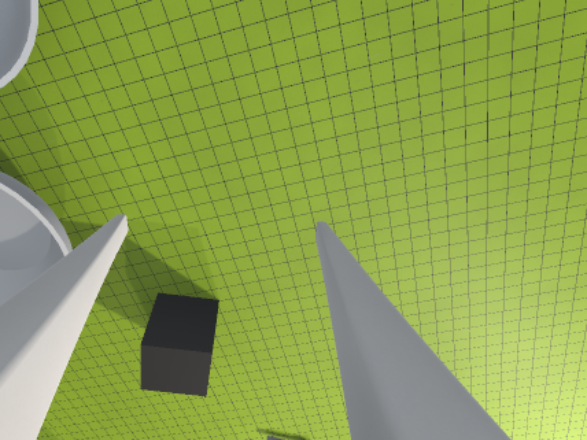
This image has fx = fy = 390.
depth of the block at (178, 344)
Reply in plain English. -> Somewhere near 23.1cm.
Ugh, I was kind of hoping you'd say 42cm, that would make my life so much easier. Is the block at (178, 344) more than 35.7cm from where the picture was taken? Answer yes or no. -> no
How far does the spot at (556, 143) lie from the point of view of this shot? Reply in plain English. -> 21.6cm.
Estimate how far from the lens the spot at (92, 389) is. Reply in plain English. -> Estimated at 31.4cm.
